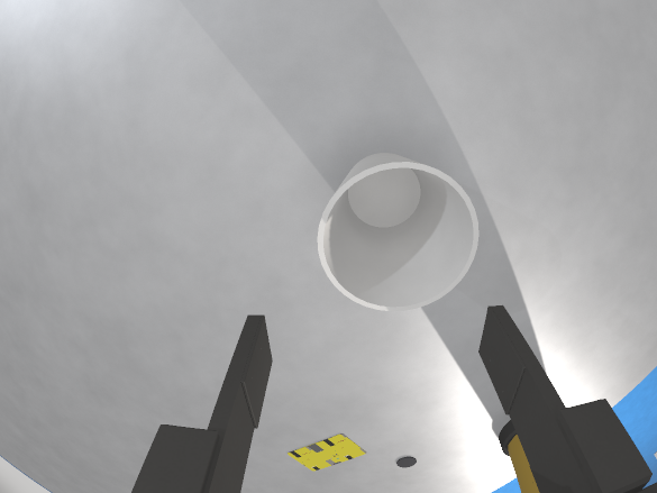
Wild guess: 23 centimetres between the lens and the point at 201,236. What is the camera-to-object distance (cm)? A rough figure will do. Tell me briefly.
About 29 centimetres from the camera.

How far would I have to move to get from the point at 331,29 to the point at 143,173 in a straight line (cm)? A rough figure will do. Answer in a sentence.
It's about 18 centimetres.

